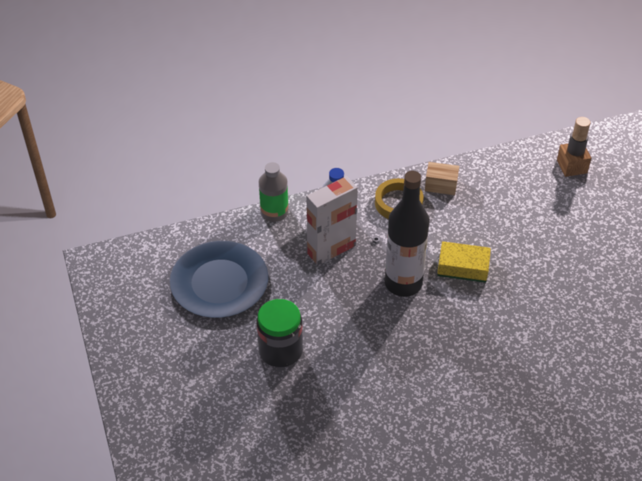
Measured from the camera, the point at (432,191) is 8 ft away.
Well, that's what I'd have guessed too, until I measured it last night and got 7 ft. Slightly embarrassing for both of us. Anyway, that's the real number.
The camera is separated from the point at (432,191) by 7 ft.
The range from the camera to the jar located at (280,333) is 6 ft.
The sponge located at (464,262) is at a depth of 6 ft.
